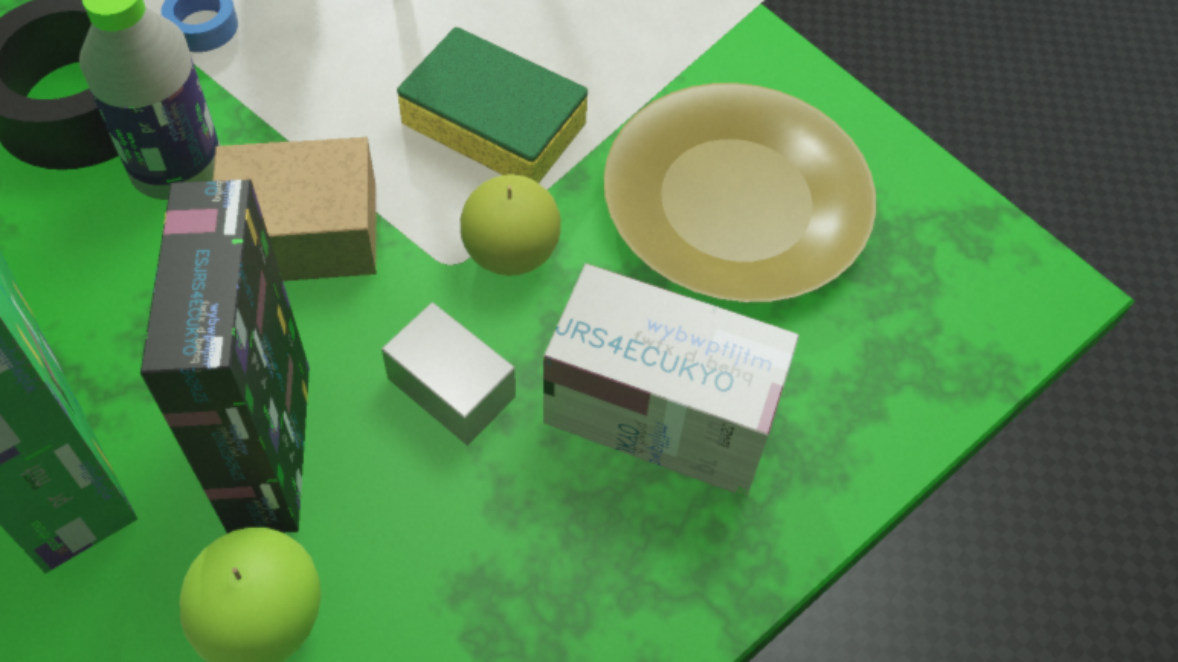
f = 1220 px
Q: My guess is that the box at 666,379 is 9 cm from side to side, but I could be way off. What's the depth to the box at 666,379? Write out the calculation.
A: Actual size ≈ 11.6 cm
Opposite edges: (550, 341), (773, 416)
Size in the image = sqrt((773 - 550)^2 + (416 - 341)^2) = 235 px
Distance from the camera = focal length * actual size / size in the image = 1220 * 11.6 / 235 = 60.2 cm
